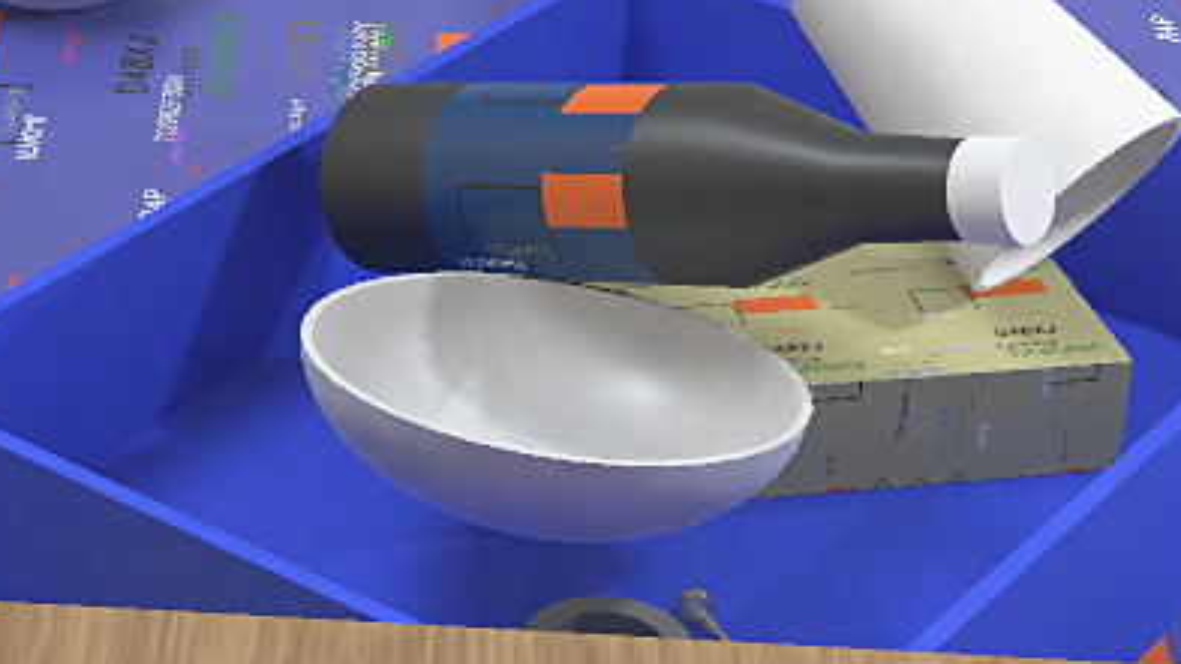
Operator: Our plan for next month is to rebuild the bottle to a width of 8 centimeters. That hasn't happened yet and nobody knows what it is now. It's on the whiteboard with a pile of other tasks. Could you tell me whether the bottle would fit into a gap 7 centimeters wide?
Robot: Yes
